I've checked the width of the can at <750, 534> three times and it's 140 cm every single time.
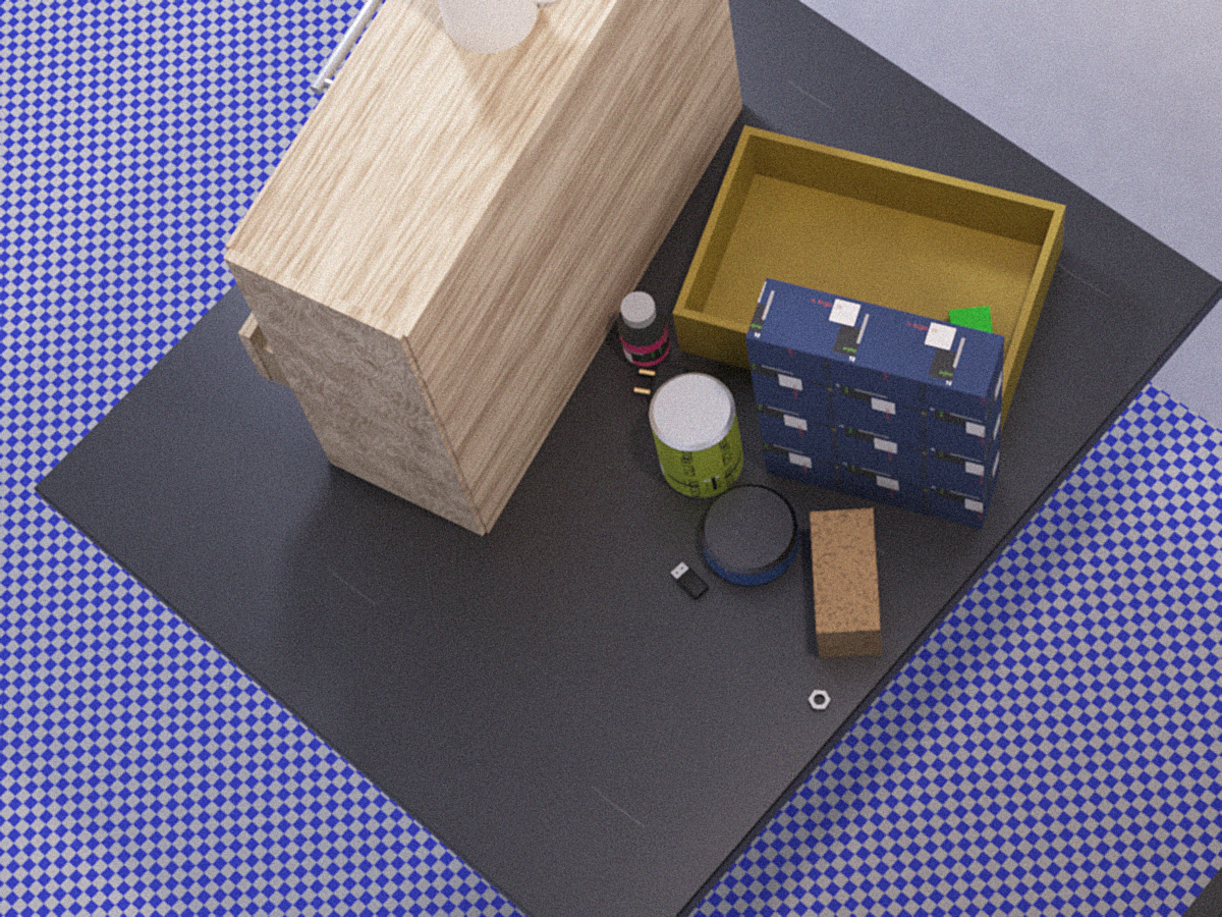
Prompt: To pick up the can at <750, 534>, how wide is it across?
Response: I think there's been a mix-up: it looks like 8 cm, not 140 cm.

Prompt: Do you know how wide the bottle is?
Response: 4 cm

